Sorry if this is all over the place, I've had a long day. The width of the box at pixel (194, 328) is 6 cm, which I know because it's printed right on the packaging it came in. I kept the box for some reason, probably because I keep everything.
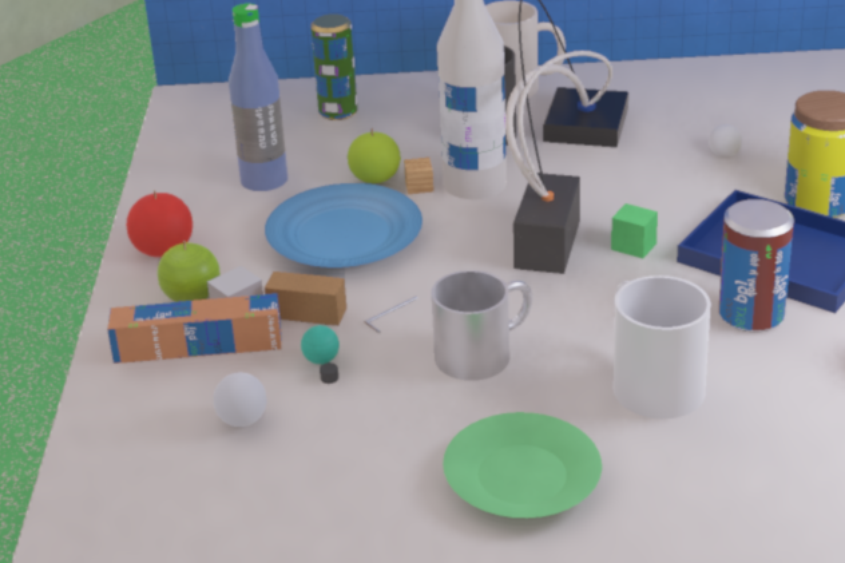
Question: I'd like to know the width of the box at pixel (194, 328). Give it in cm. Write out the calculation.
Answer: Actual size = 6.0 cm (given)
Answer: 6.0 cm
